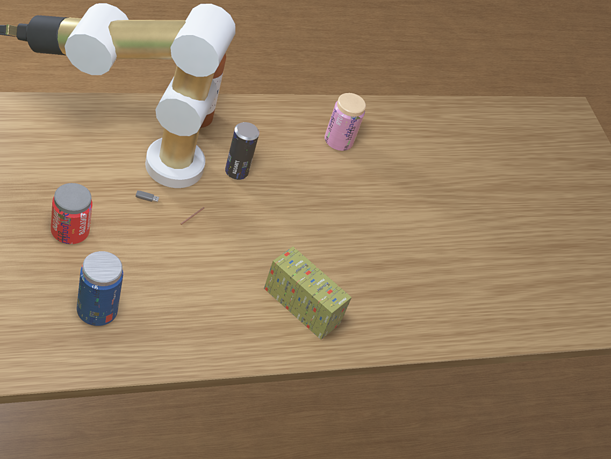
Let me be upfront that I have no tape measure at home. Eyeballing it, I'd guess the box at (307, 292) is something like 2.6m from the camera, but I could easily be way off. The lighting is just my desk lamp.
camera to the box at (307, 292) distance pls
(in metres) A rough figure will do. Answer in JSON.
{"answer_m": 2}

